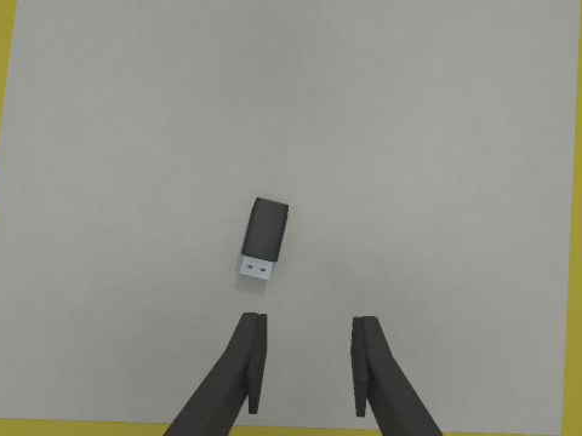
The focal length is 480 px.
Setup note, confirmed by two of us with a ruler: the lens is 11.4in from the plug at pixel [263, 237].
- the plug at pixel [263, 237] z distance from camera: 11.4in
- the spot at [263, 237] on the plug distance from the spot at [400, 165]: 4in
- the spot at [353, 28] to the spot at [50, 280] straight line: 9.6in
